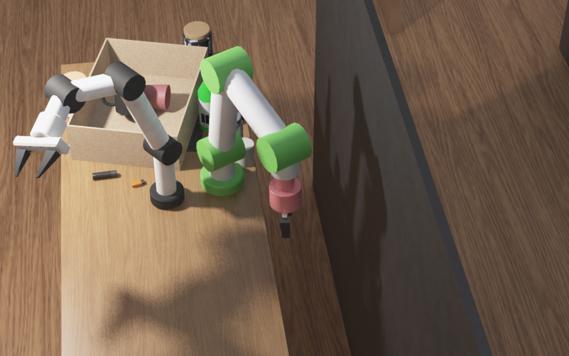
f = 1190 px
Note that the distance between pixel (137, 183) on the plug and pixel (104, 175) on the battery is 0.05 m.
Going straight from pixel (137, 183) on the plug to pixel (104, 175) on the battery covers 0.05 m.
